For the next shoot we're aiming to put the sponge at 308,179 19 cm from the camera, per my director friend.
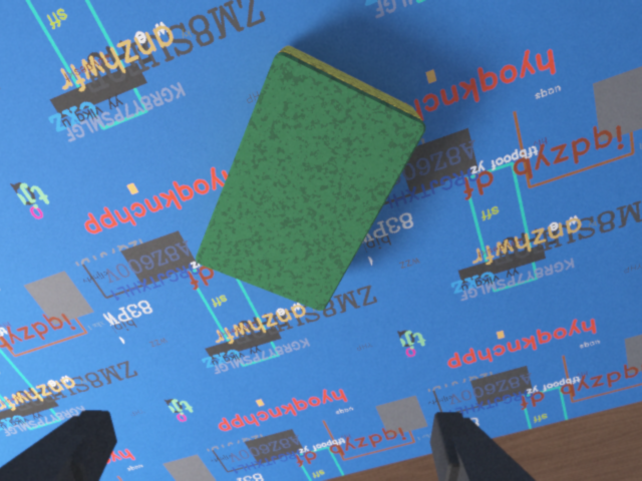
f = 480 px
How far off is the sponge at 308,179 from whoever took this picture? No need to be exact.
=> about 22 cm
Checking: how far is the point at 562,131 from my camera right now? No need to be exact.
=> about 24 cm
